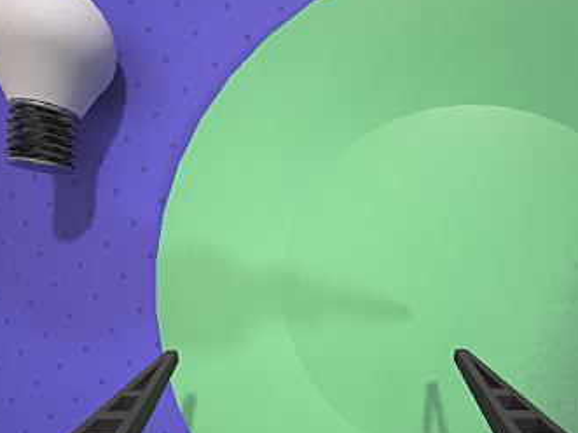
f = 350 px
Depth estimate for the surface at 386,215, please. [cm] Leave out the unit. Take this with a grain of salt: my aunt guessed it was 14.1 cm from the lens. 14
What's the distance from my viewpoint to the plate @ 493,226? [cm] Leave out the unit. 12.8
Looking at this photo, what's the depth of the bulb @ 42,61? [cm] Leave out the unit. 15.6
